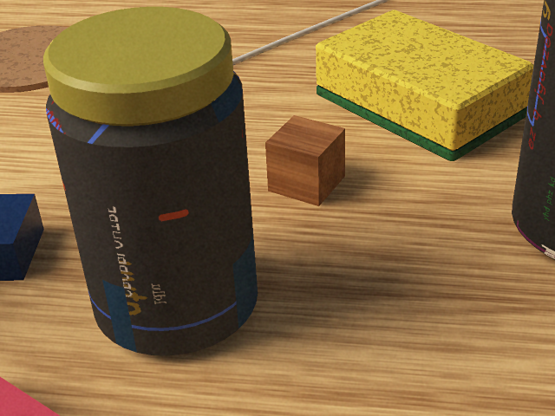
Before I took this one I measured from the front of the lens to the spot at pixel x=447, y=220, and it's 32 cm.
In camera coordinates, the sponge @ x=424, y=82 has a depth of 35 cm.
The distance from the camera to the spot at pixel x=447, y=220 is 32 cm.
